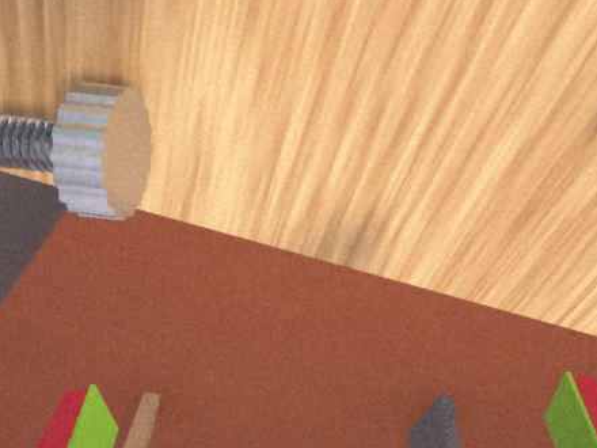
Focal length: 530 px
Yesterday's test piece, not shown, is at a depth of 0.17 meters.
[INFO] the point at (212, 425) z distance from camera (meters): 2.154
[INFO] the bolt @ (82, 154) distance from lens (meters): 0.138
